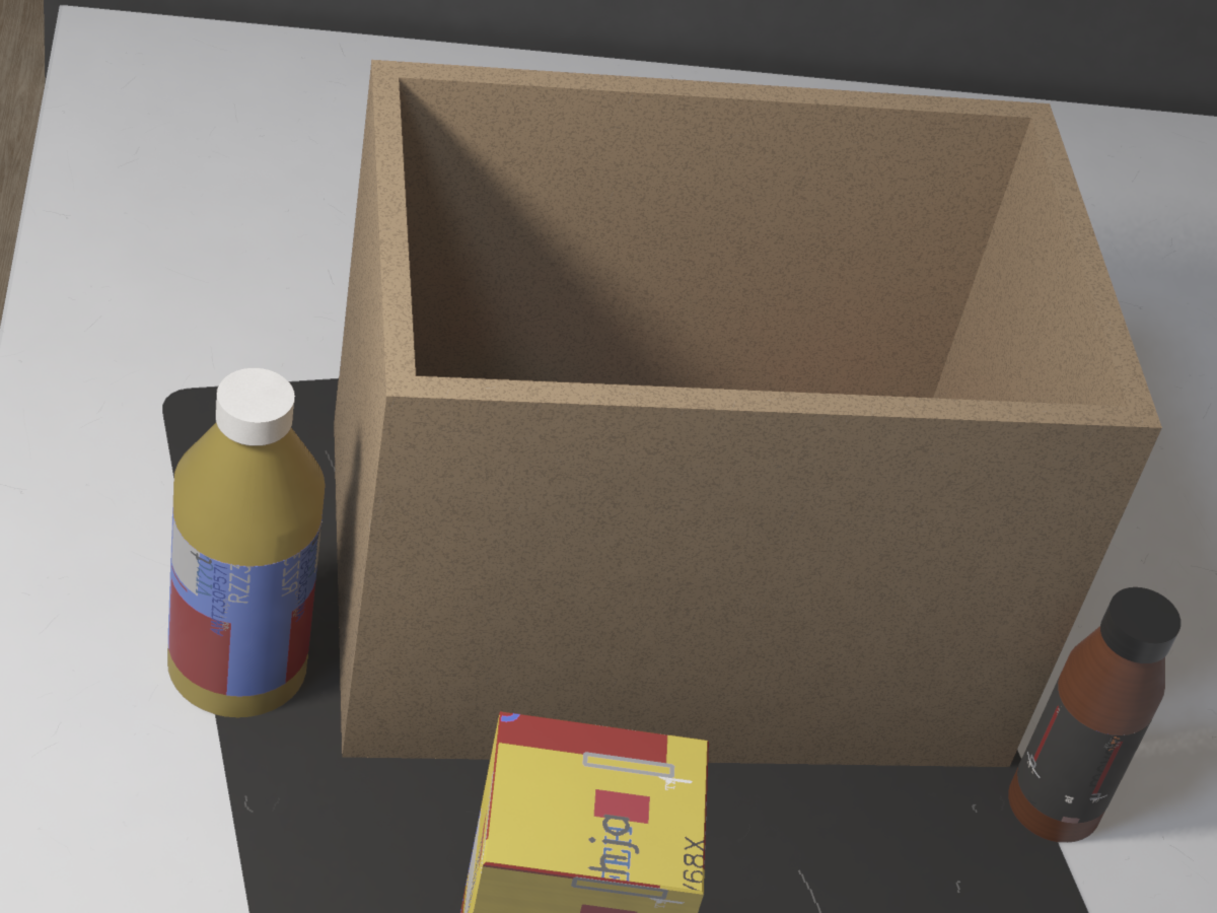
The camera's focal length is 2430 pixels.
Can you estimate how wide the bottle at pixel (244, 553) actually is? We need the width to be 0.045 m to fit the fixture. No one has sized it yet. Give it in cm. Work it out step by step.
Depth ~ 99.4 cm
Edge pixels: (172, 539), (319, 546)
Size in pixels = sqrt((319 - 172)**2 + (546 - 539)**2) = 147 px
Physical size = depth * size in pixels / focal length = 99.4 * 147 / 2430 = 6.0 cm
